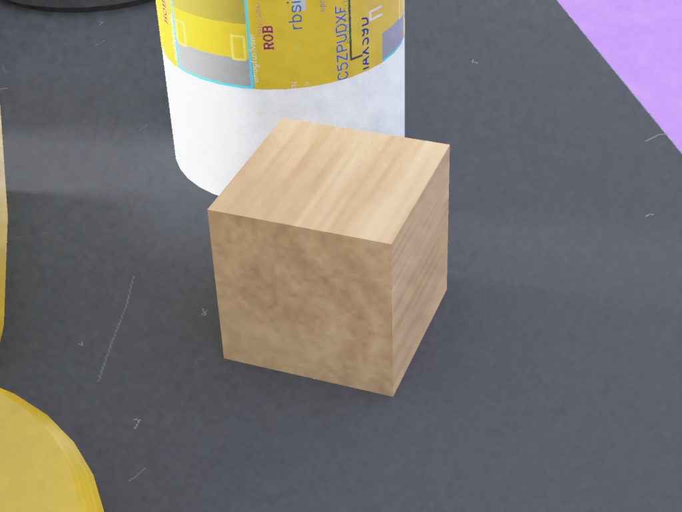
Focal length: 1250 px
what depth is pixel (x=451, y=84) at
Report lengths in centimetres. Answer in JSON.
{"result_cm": 44.5}
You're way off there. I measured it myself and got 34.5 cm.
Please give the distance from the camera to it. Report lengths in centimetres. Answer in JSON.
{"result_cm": 34.5}
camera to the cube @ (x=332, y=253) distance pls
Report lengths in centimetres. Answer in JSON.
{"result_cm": 22.7}
